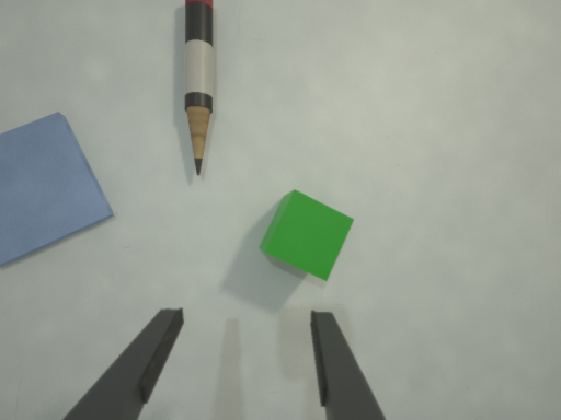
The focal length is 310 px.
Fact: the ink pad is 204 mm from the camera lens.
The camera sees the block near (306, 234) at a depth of 159 mm.
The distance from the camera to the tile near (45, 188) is 167 mm.
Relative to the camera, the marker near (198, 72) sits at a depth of 174 mm.
